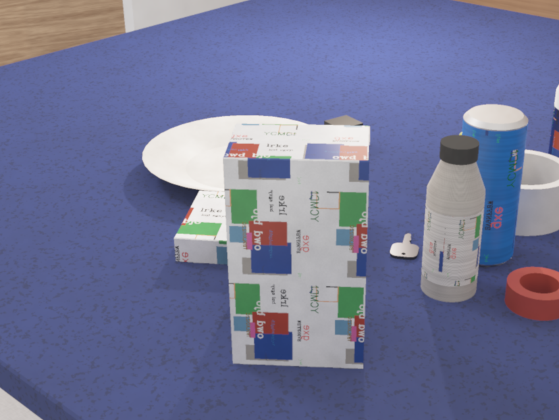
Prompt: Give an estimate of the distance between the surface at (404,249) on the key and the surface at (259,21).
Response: Around 80.9 cm.

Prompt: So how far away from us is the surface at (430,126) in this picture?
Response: Around 109.7 cm.

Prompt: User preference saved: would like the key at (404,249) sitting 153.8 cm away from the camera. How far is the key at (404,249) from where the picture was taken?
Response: Around 82.2 cm.

